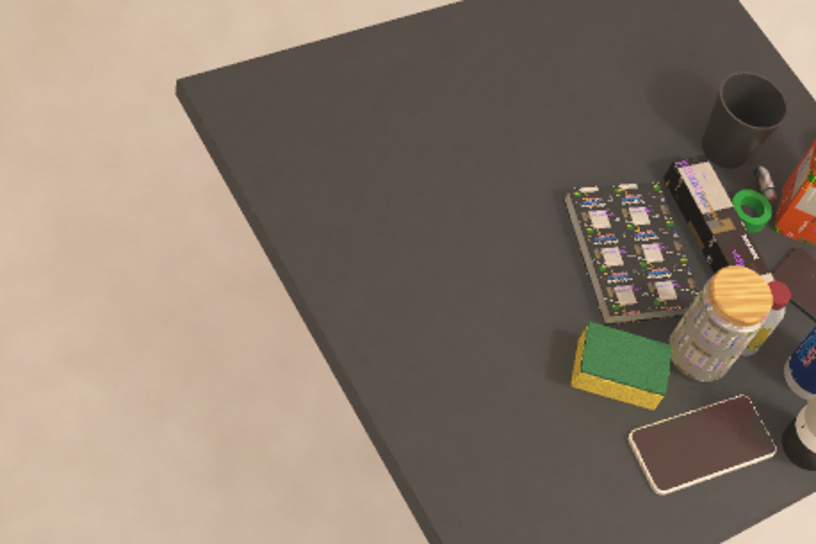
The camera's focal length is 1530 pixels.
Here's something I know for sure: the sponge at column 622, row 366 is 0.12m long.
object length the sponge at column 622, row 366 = 0.12m
